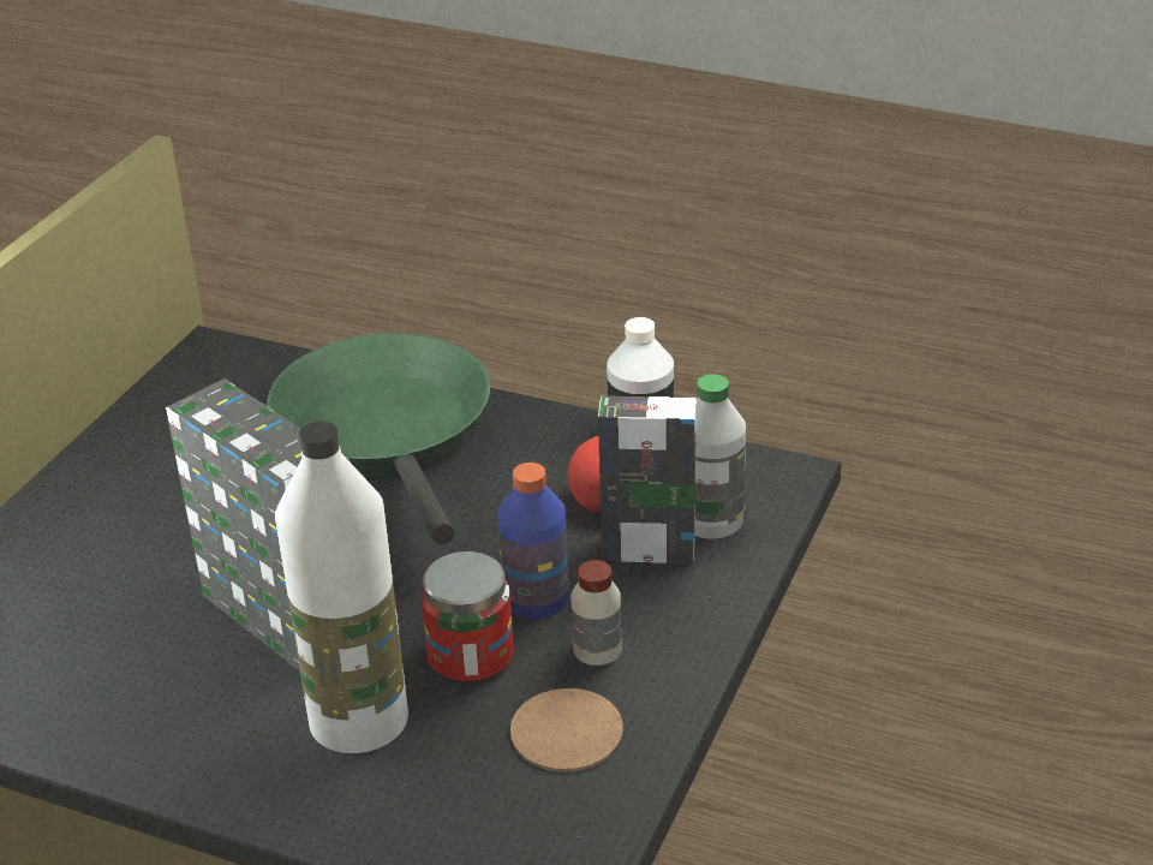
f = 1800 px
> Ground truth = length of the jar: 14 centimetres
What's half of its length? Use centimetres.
7 centimetres
